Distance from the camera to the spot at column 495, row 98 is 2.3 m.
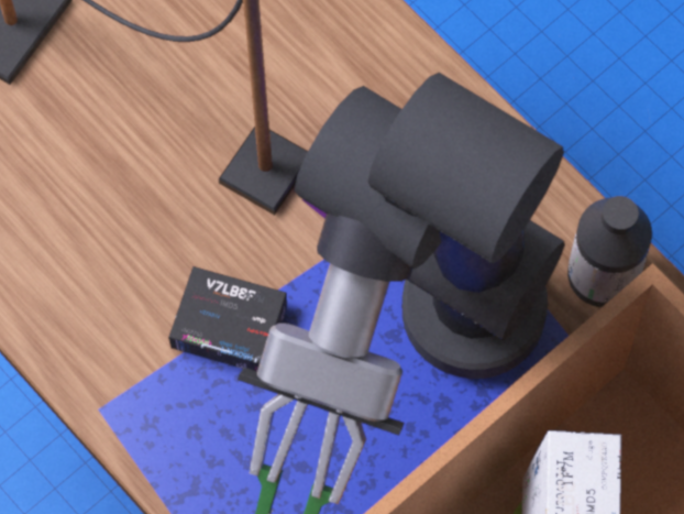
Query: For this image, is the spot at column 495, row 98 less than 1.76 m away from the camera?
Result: No
